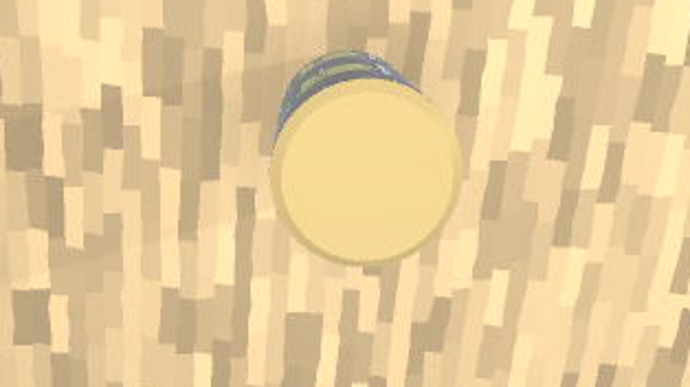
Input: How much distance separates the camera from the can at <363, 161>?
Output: The range from the camera to the can at <363, 161> is 26.1 cm.
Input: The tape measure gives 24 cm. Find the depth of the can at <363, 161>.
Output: Relative to the camera, the can at <363, 161> sits at a depth of 24 cm.
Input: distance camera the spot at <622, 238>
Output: The spot at <622, 238> sits 37.1 cm from the camera.
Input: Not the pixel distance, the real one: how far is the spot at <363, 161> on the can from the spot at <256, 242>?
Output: Taking depth into account, the spot at <363, 161> on the can and the spot at <256, 242> are 13.5 cm apart.
